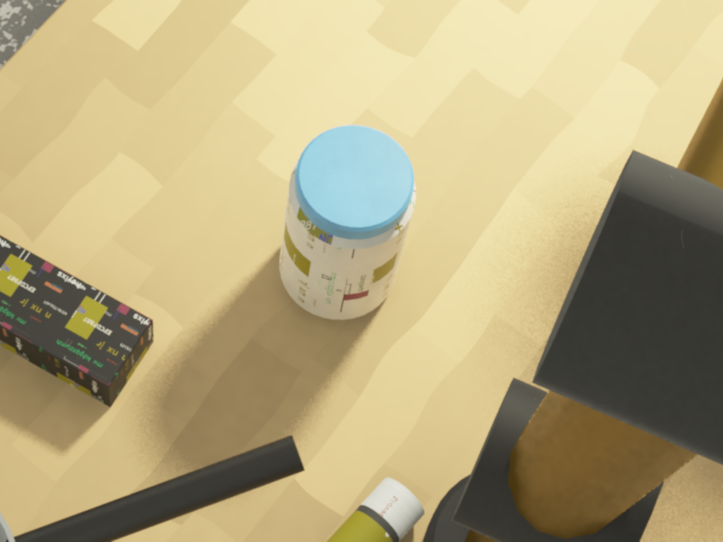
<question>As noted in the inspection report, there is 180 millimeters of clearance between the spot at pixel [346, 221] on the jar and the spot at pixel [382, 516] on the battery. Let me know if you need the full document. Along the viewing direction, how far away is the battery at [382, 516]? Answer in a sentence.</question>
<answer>It's 1105 millimeters away.</answer>
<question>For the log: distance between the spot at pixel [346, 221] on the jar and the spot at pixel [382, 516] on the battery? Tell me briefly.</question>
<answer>180 millimeters, going by the figure you gave.</answer>
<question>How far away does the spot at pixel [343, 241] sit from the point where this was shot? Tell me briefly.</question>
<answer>Depth: 1079 millimeters.</answer>
